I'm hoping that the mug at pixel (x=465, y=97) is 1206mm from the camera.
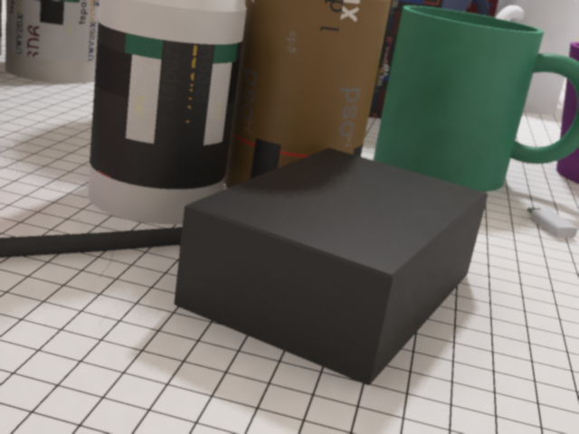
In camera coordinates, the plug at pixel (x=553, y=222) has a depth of 367mm.
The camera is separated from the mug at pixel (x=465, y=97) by 395mm.
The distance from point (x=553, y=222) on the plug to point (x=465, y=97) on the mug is 78mm.
